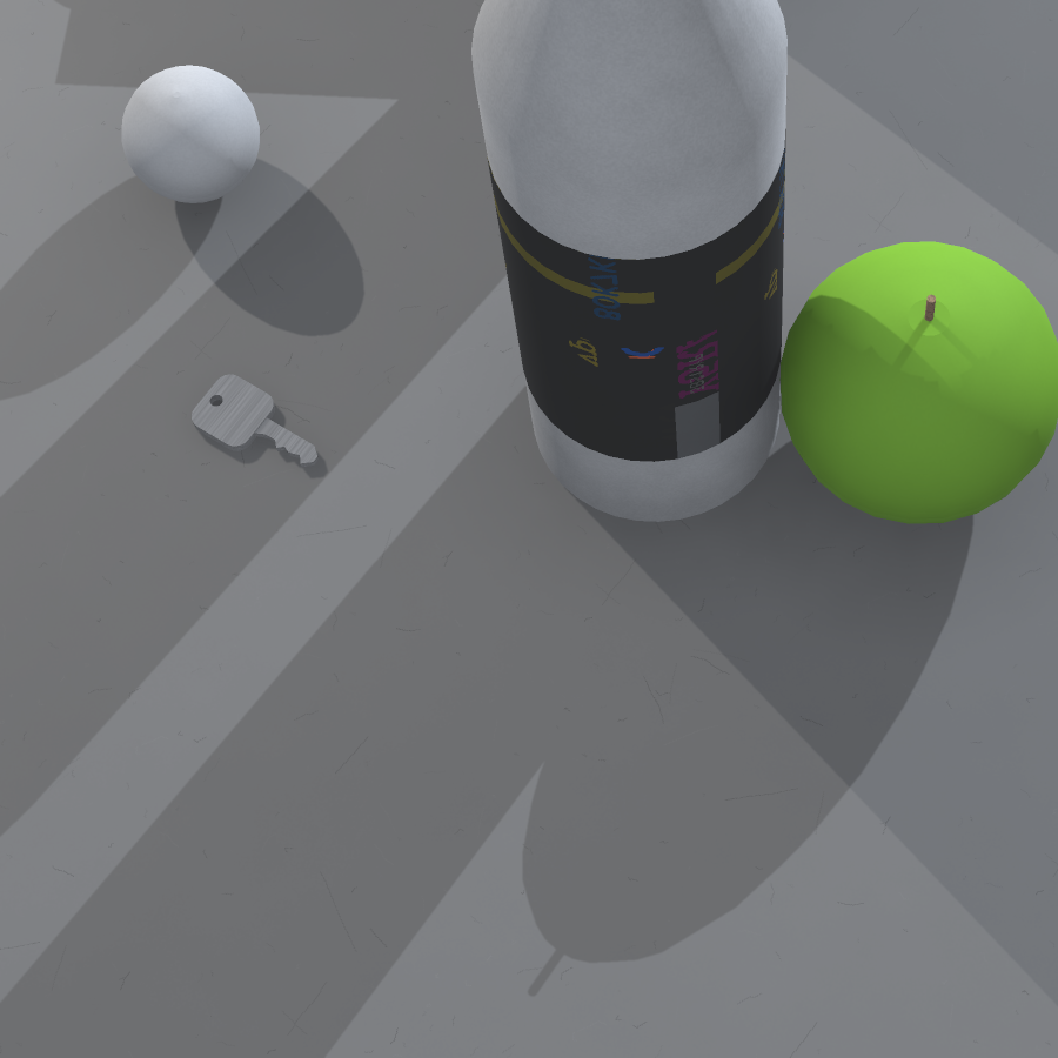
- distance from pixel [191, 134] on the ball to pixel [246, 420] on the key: 8.9 cm
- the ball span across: 4.2 cm
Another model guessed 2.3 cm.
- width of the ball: 4.2 cm
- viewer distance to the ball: 77.6 cm
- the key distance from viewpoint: 77.3 cm
